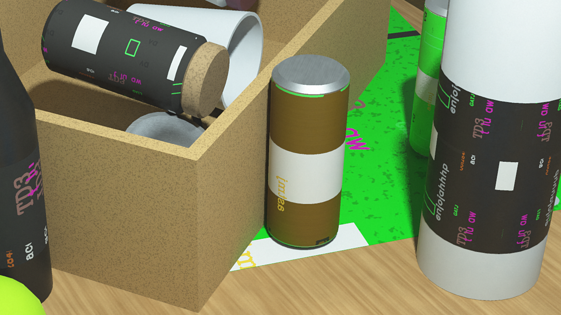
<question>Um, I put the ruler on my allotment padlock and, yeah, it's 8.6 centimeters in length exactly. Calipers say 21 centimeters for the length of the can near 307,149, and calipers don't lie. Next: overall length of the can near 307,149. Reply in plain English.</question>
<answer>The true length of the can near 307,149, not its pixel size, is 21 centimeters.</answer>
